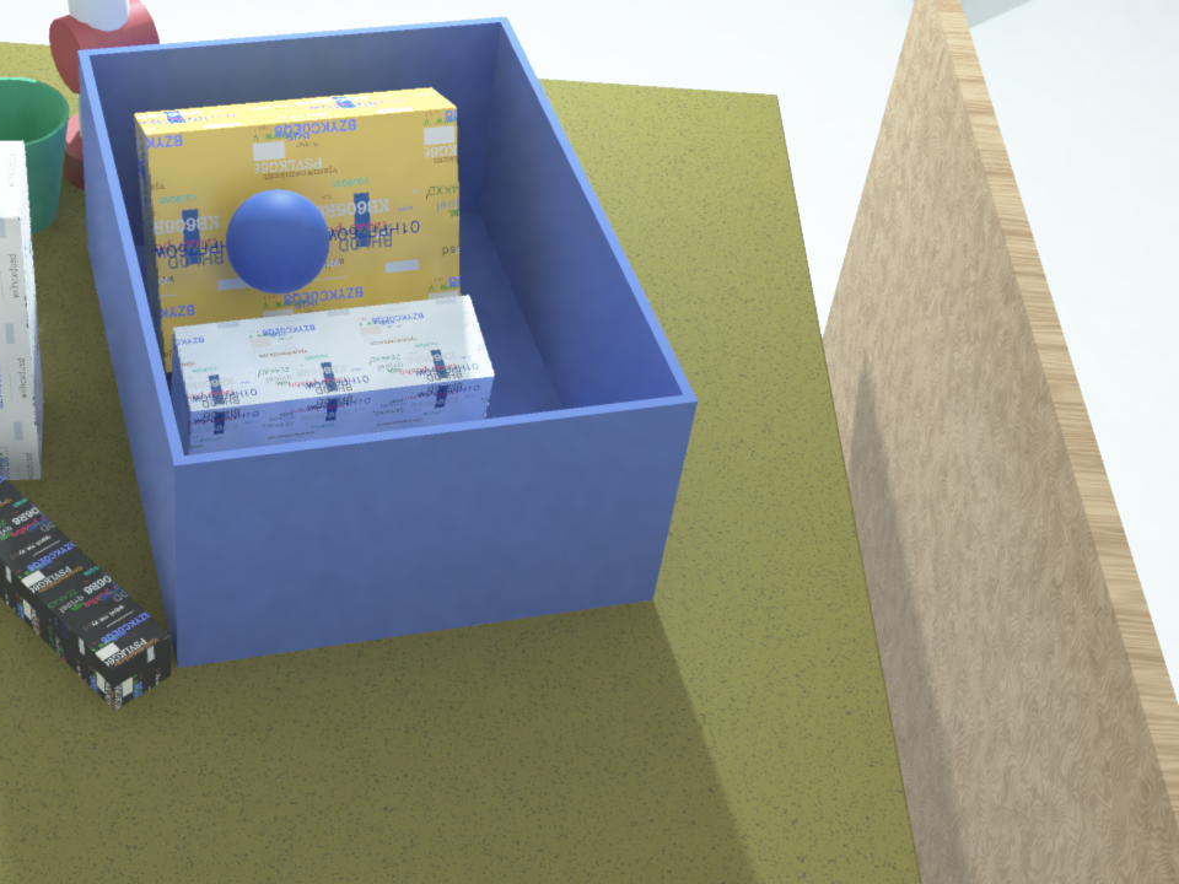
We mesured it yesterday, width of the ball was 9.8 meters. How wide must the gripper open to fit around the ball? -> About 0.06 meters, going by the photo. Is 9.8 meters a typo?
